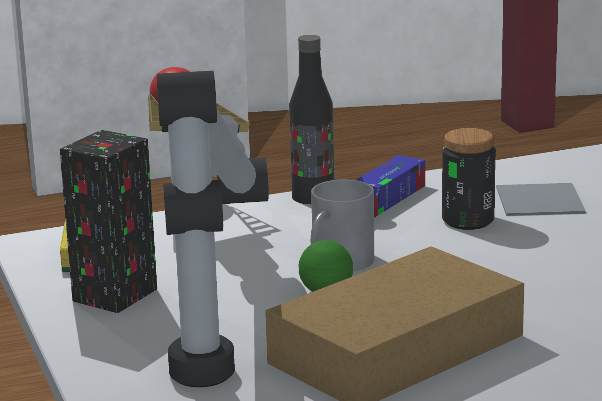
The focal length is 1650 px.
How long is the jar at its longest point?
0.13 metres.

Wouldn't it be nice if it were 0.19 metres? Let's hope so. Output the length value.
0.13 metres.

